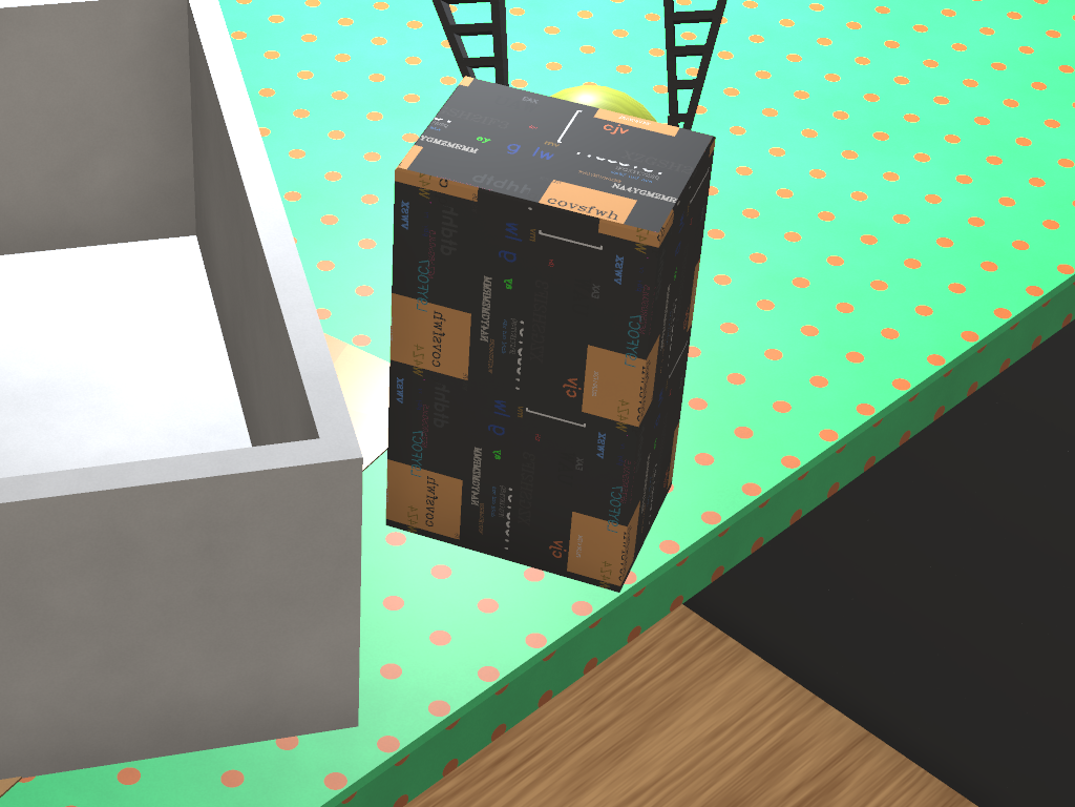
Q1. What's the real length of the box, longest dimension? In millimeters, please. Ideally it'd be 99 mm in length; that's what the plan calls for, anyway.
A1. Maybe 170 mm.

